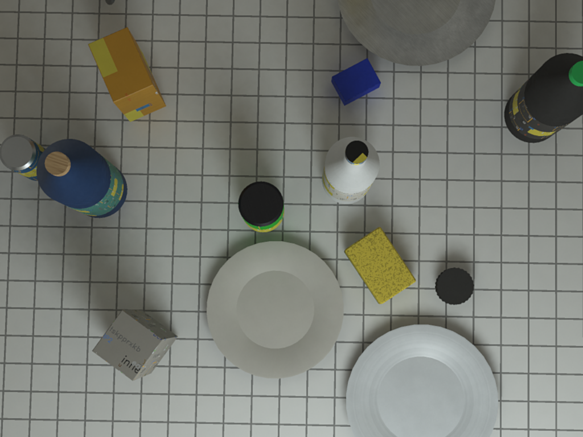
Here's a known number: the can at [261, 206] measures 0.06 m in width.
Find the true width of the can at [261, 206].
Measured across, the can at [261, 206] comes to 0.06 m.
